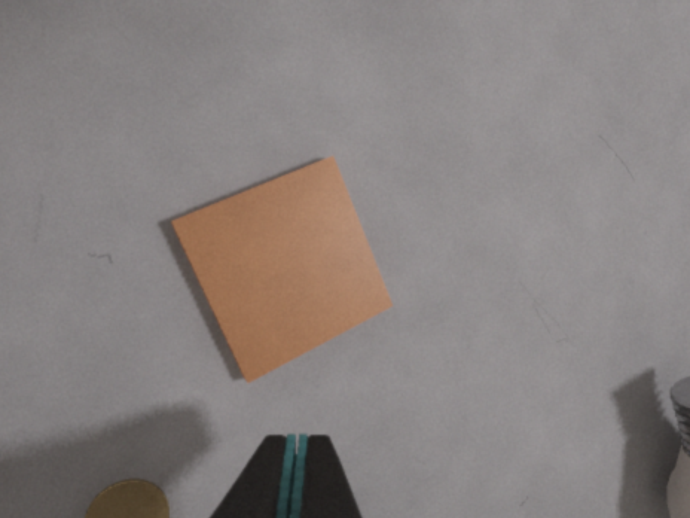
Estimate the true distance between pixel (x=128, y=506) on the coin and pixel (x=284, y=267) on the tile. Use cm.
8.2
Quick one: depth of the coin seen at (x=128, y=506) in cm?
15.2
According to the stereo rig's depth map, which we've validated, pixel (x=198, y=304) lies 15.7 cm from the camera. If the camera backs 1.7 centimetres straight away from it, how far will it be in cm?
17.4
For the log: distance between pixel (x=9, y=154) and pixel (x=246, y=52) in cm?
7.1
